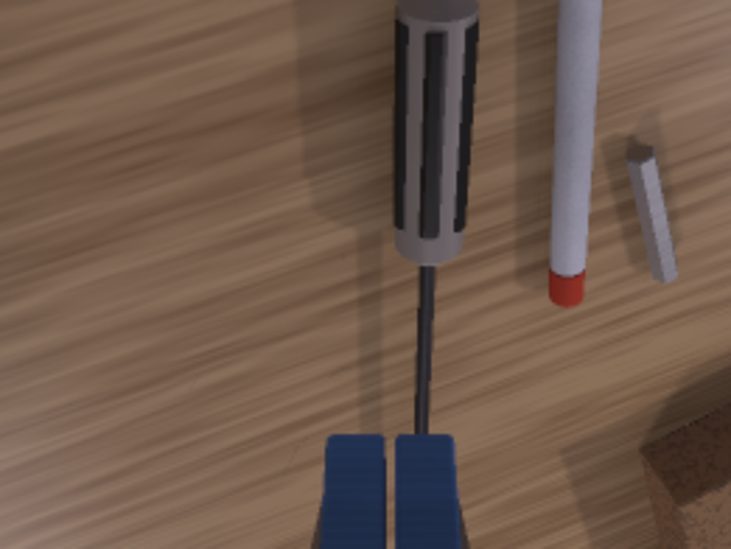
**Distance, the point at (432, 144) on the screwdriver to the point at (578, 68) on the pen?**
about 1.4 inches

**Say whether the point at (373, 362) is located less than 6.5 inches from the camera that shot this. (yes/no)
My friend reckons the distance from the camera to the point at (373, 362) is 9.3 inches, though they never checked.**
no

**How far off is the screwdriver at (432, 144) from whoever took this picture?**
about 7.5 inches

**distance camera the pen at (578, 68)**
about 7.8 inches

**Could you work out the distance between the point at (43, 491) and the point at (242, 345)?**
about 2.3 inches

